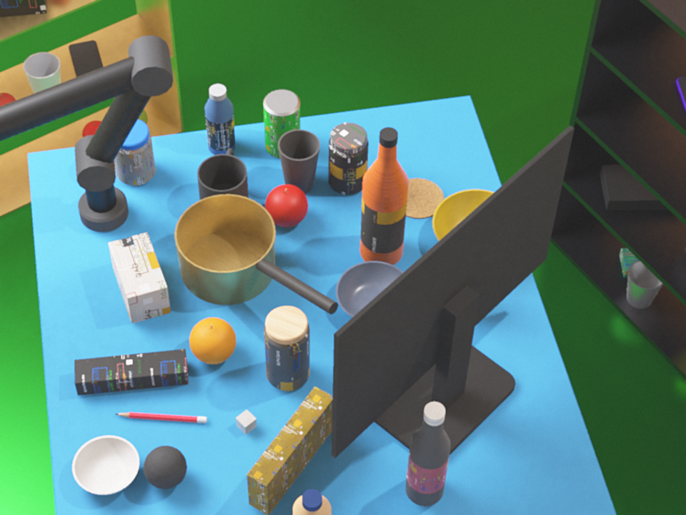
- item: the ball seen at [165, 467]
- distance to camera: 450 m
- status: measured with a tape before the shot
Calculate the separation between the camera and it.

It looks closer to 2.12 m, so I'd double-check that 450 m.

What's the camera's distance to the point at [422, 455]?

2.04 m

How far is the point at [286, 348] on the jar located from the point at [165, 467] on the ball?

0.26 m

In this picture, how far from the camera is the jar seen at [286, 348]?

2.17 m

